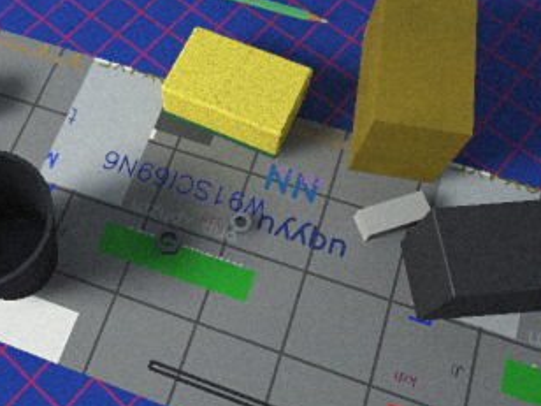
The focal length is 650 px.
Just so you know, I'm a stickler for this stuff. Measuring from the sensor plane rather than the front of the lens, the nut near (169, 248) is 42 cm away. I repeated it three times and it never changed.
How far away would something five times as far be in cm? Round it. 210 cm
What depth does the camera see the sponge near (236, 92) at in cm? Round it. 44 cm
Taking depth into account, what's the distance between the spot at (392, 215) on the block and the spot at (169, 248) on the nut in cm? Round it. 15 cm
